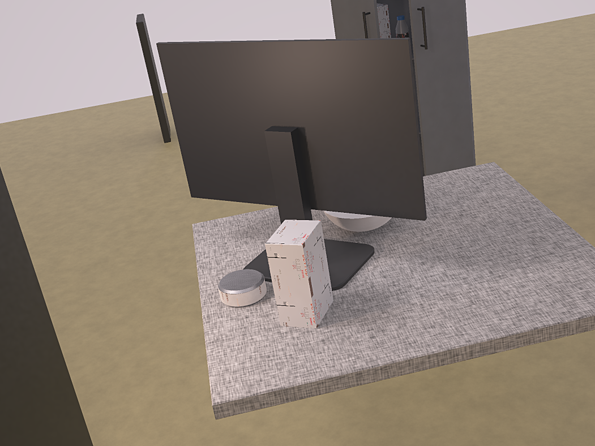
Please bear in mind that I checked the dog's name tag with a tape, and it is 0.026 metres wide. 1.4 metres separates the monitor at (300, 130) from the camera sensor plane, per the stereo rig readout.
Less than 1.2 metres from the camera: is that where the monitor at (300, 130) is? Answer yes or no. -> No
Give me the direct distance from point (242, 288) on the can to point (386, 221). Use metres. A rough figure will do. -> 0.4
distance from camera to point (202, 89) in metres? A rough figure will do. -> 1.5
